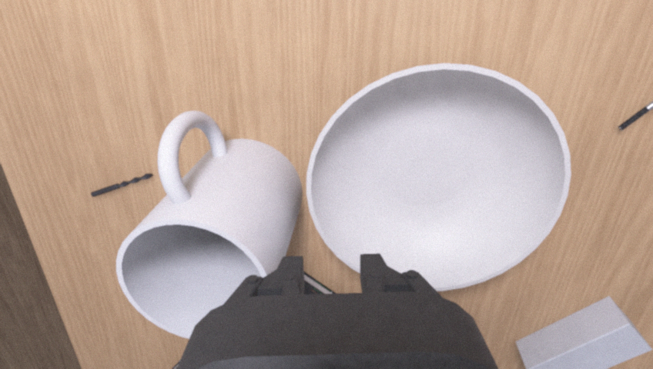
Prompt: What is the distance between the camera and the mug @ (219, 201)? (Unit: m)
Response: roughly 0.207 meters

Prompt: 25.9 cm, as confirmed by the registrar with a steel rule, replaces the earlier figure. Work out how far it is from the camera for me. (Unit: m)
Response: 0.259 meters

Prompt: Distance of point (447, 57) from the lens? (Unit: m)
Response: roughly 0.304 meters

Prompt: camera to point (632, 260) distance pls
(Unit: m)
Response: roughly 0.371 meters

